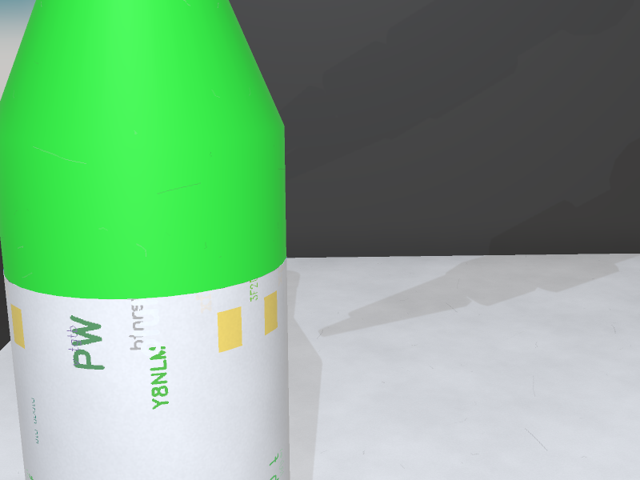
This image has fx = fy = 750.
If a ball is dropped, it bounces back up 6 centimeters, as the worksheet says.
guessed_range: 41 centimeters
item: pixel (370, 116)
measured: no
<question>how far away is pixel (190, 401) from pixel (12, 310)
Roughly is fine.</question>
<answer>5 centimeters.</answer>
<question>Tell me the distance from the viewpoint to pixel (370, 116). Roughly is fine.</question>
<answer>76 centimeters.</answer>
